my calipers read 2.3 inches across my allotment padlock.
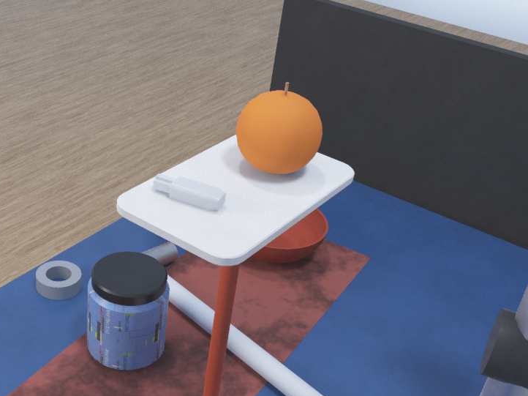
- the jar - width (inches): 3.3
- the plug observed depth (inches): 21.3
